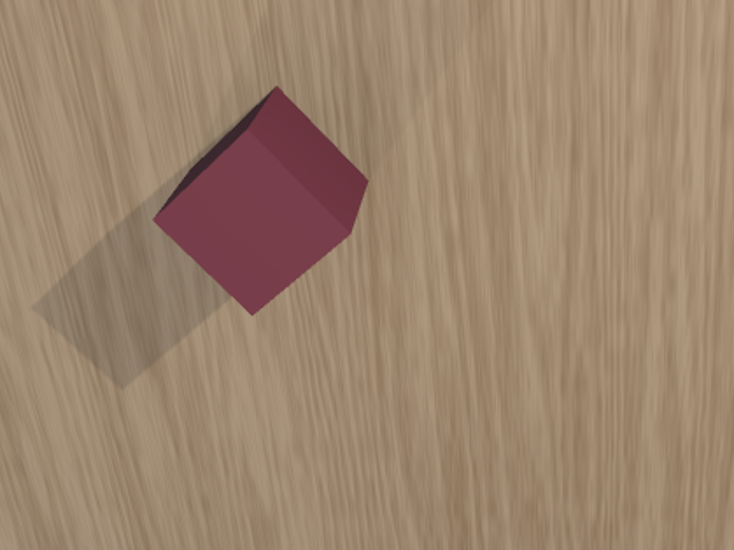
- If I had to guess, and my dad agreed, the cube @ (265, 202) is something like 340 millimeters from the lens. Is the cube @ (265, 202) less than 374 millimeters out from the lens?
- yes
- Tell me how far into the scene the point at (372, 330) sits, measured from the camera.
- 351 millimeters or so.
